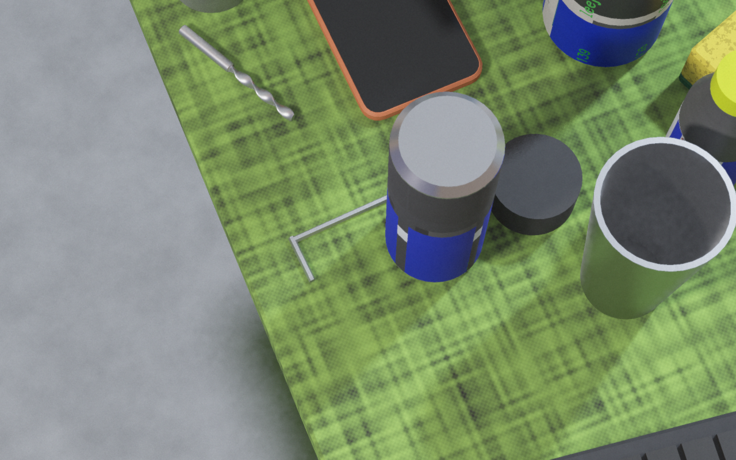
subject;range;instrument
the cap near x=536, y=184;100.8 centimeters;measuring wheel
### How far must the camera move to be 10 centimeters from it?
Going by the figure you gave, it's 90.8 centimeters.

